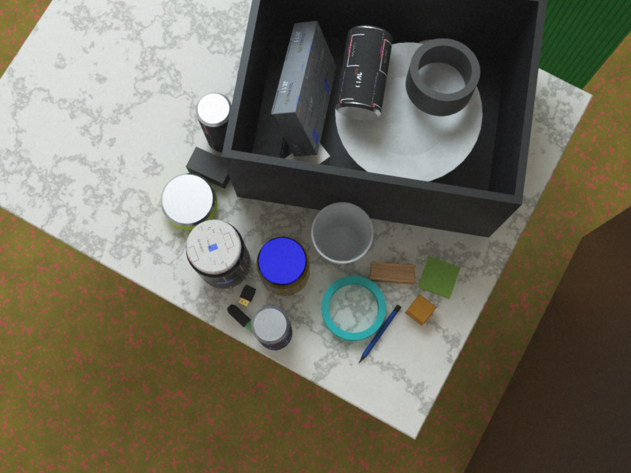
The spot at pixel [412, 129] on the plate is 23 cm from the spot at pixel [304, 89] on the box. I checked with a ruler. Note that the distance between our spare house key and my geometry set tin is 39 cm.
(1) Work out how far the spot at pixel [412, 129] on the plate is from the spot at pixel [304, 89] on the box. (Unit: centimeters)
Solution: It comes to 23 cm.
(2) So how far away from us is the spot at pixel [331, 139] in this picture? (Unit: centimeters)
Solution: 184 cm from the camera.
